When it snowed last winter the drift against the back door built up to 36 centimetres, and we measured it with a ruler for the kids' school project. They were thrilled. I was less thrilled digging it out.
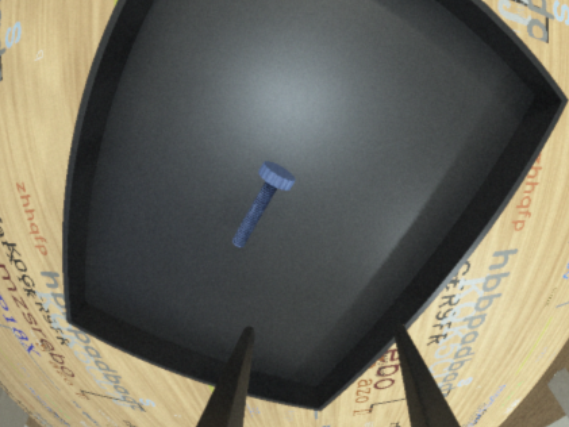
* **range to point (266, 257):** 18.6 centimetres.
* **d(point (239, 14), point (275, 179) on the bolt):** 8.9 centimetres.
